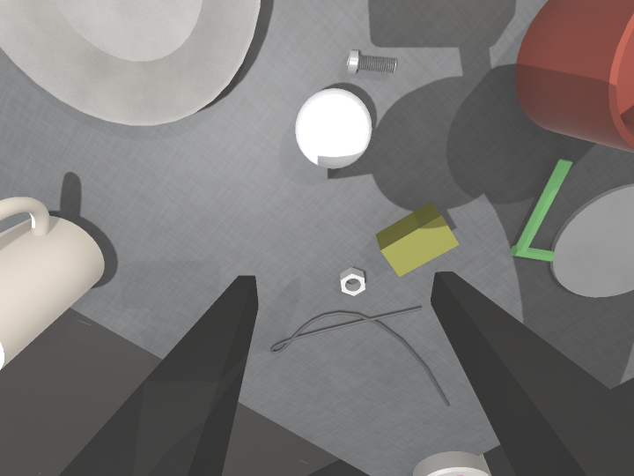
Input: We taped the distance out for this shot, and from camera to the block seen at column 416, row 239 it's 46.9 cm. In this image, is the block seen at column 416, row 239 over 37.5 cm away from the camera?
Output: yes
